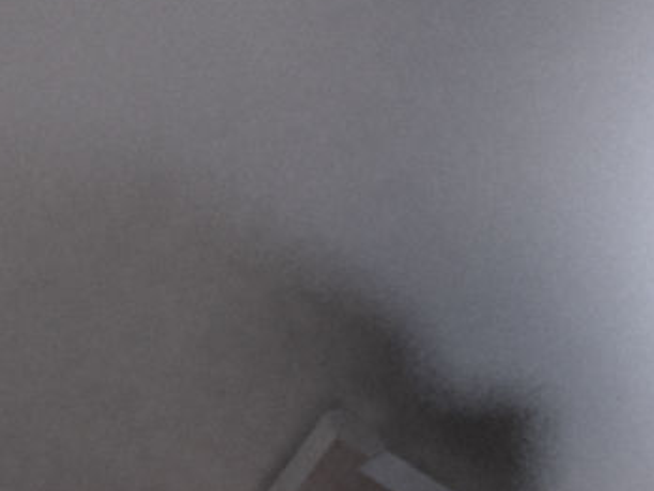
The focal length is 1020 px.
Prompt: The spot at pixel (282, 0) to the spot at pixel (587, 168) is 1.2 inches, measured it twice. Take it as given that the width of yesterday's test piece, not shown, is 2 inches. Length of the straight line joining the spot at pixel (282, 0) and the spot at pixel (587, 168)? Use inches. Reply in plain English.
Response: It comes to 1.2 inches.

